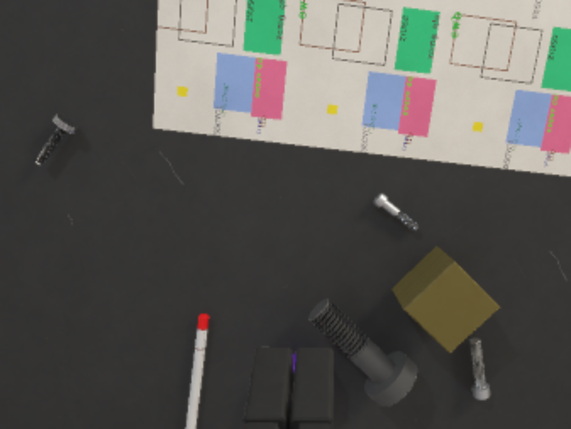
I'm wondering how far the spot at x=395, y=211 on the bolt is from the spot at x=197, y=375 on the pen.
7.1 inches or so.
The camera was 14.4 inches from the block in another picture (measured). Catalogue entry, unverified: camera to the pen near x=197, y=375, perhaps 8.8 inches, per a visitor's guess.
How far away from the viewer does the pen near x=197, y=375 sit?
Estimated at 13.8 inches.
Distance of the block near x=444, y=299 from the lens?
I'd estimate 11.8 inches.
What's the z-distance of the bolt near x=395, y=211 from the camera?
It's roughly 12.9 inches from the lens.
